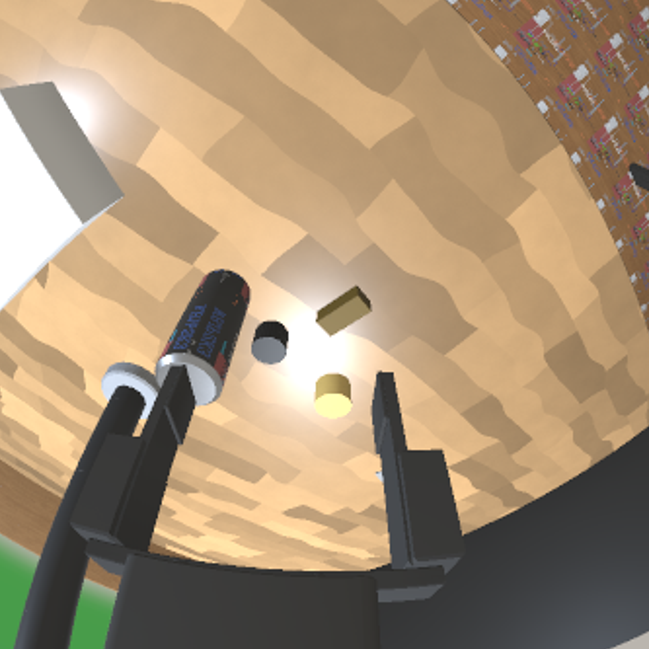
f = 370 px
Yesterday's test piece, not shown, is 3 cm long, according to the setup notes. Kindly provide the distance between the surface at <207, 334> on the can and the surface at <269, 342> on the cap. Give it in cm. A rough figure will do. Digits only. 10
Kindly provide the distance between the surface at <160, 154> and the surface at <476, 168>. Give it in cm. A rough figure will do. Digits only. 28
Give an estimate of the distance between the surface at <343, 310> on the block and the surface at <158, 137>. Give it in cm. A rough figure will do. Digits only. 23
